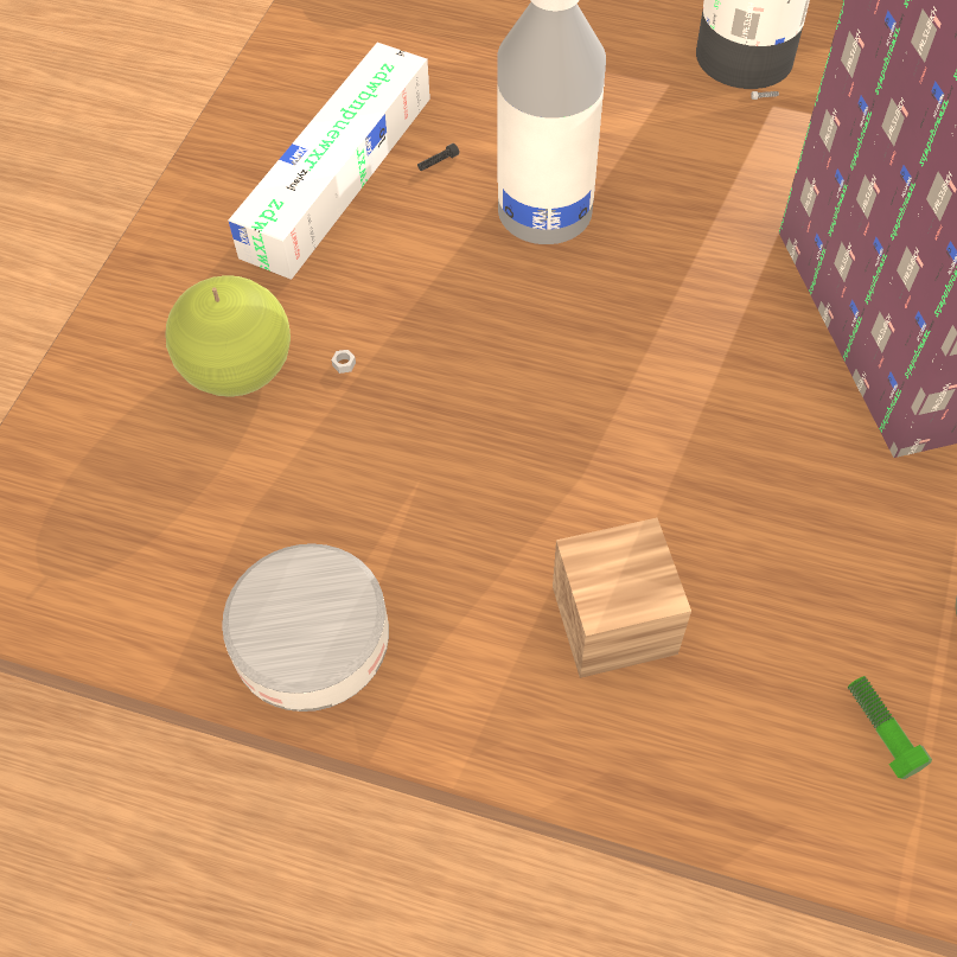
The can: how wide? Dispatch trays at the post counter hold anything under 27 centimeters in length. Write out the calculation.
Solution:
Distance from the camera ≈ 62.2 cm
Endpoints: (226, 643), (386, 611)
Size in the image = √((386 − 226)² + (643 − 611)²) = 163 px
Focal length ≈ 1200 px
Real size = distance from the camera × size in the image / focal length = 62.2 × 163 / 1200 = 8.4 cm
